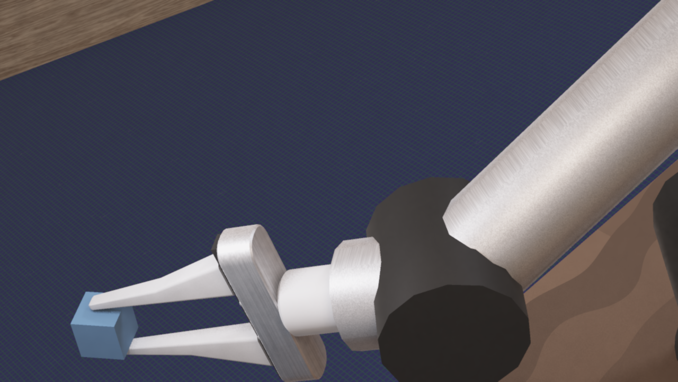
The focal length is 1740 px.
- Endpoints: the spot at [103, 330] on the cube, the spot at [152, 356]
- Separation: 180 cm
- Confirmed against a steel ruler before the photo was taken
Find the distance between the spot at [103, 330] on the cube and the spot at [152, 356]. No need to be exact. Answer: 180 cm
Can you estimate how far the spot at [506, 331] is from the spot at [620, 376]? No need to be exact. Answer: 36 cm
